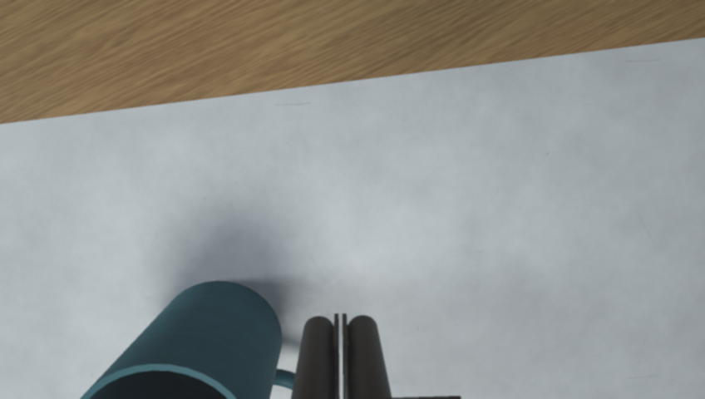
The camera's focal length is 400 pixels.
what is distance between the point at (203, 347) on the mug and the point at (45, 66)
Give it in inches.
7.6 inches
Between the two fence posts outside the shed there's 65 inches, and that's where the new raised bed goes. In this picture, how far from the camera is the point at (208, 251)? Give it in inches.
10.3 inches
